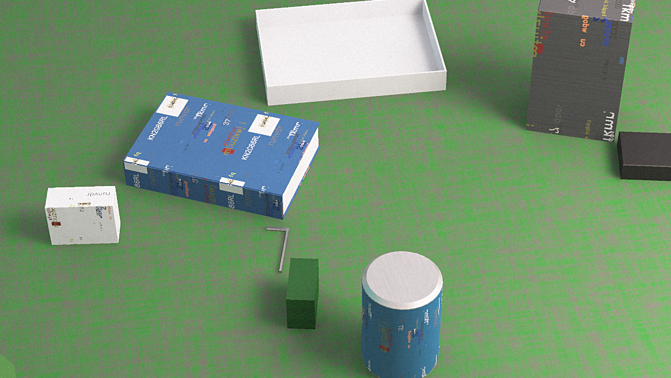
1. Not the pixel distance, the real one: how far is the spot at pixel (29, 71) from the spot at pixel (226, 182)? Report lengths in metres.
0.3 m.
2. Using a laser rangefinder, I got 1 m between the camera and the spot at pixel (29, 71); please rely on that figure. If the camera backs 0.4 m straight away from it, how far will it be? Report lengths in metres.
1.4 m.
